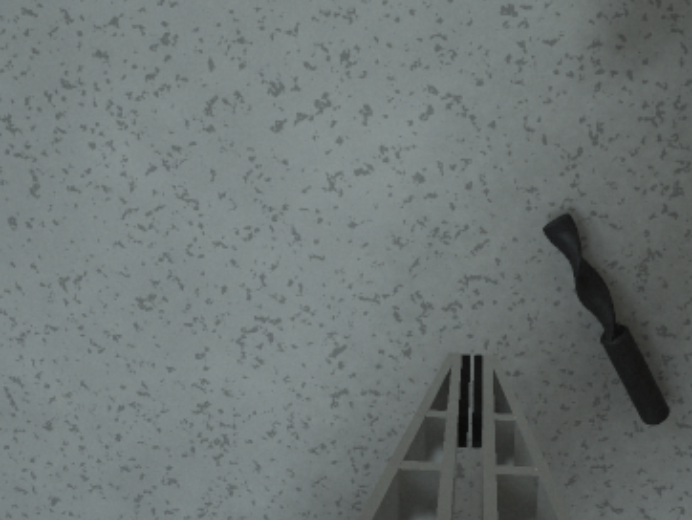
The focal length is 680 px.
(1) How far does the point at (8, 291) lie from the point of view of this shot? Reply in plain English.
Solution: The point at (8, 291) sits 313 mm from the camera.
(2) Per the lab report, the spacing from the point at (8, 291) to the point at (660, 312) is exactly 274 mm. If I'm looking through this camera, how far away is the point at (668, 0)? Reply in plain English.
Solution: The point at (668, 0) has a depth from the camera of 213 mm.
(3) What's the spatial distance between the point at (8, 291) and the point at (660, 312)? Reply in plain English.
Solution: Measured point to point, the point at (8, 291) and the point at (660, 312) are 274 mm apart.
